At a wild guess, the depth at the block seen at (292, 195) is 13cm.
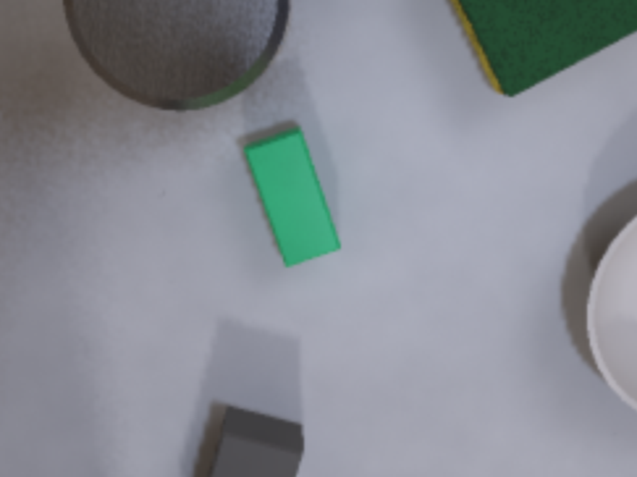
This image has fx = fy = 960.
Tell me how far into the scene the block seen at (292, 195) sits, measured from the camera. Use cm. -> 41.5
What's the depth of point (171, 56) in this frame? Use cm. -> 31.6
